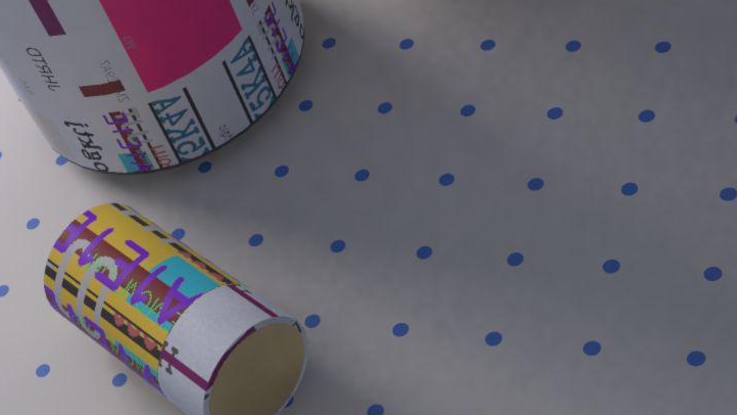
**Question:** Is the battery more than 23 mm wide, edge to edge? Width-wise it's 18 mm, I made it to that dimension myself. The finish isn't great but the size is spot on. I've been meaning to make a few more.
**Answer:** no

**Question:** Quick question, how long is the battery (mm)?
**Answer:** It's 40 mm long.

